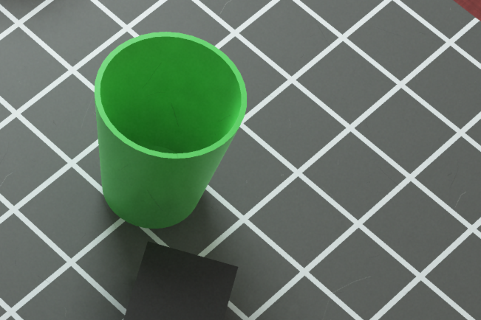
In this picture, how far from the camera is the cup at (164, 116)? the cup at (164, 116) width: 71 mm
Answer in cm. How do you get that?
True span: about 7.1 cm (from the question)
Opposite edges: (94, 92), (220, 161)
Apparent span = sqrt((220 - 94)^2 + (161 - 92)^2) = 144 px
Focal length: about 1780 px
Distance from the camera = focal length * true span / apparent span = 1780 * 7.1 / 144 = 87.8 cm
